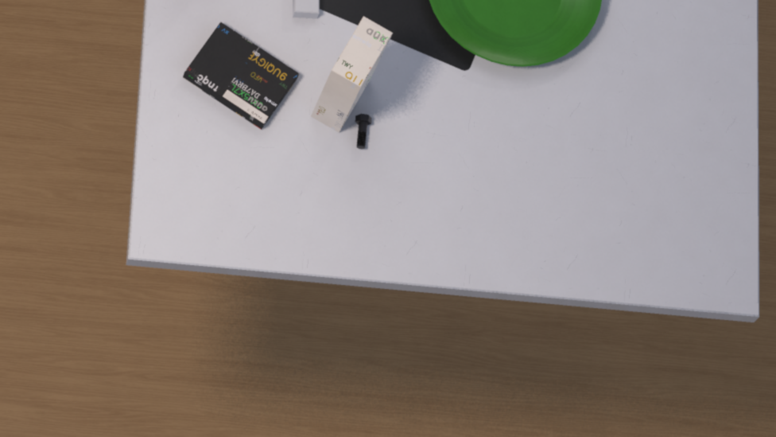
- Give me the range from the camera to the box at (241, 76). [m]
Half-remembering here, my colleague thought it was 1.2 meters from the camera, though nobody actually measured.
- around 3.97 meters
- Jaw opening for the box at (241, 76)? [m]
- around 0.12 meters
